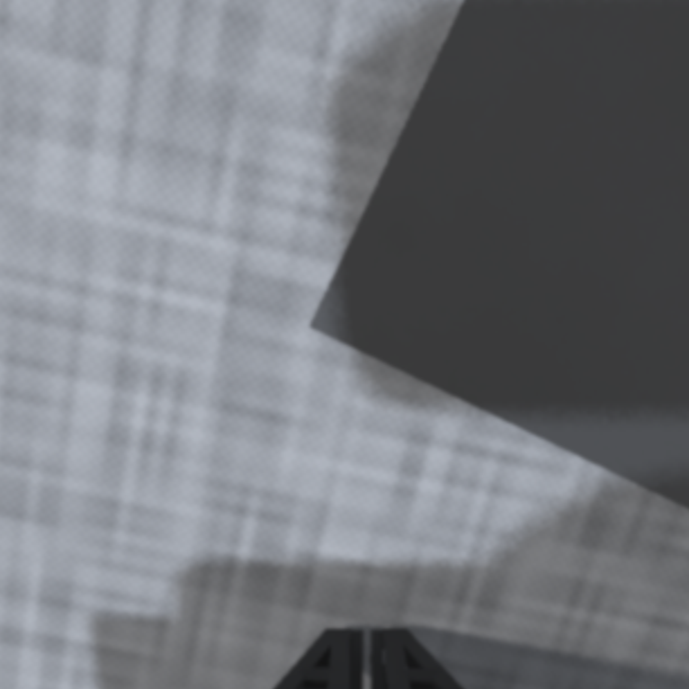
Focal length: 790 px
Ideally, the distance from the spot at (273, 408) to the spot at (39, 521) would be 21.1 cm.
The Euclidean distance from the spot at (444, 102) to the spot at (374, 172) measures 1.1 cm.
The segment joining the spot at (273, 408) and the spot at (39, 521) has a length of 3.5 cm.
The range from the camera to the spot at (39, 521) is 10.1 cm.
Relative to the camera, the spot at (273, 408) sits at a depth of 9.8 cm.
